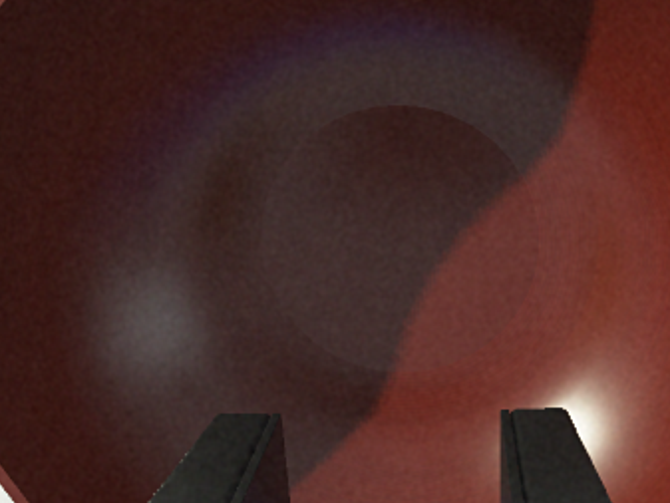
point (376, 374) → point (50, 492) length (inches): 3.5
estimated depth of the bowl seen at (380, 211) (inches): 8.4
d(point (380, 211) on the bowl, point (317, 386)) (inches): 2.2
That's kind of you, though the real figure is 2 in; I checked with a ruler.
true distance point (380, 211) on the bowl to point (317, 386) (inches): 2
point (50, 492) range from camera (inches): 6.7
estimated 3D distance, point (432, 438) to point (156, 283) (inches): 3.2
